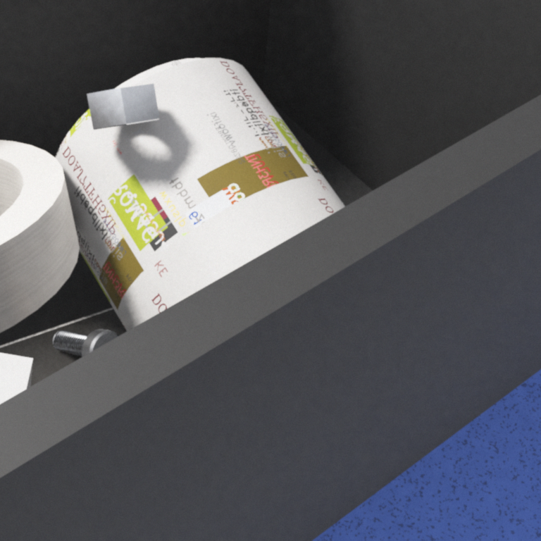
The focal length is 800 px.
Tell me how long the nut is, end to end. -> It comes to about 0.019 meters.
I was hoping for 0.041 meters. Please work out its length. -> 0.019 meters end to end.
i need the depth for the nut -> It's 0.222 meters away.
